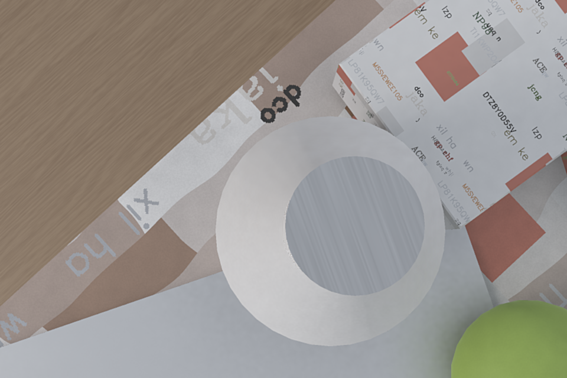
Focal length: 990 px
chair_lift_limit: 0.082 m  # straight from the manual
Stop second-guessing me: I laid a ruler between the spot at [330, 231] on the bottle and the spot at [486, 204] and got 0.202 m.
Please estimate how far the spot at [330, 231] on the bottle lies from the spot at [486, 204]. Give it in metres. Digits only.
0.202
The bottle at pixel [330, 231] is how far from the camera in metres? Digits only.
0.171
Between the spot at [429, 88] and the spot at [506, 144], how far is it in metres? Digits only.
0.035
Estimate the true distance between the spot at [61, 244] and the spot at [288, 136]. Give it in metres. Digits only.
0.903
